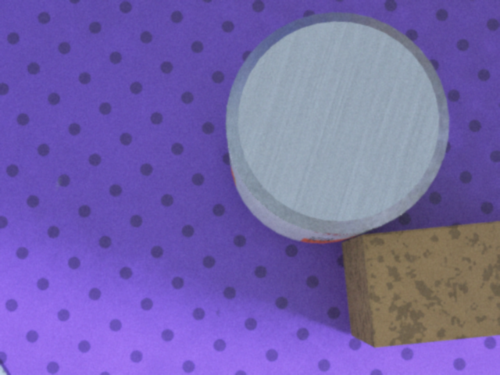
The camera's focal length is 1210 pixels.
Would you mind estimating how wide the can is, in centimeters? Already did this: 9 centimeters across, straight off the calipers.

9

